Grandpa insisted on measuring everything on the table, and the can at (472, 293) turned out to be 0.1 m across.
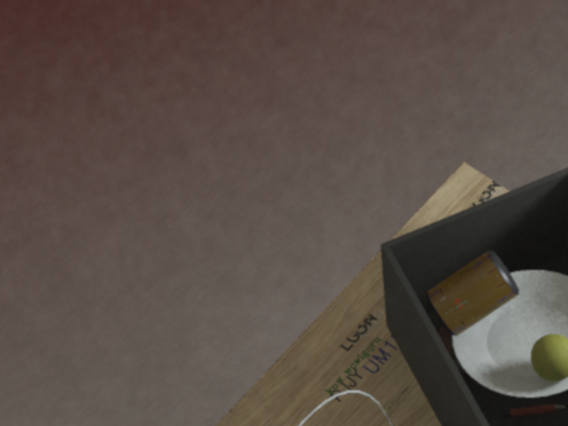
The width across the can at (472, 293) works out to 0.1 m.
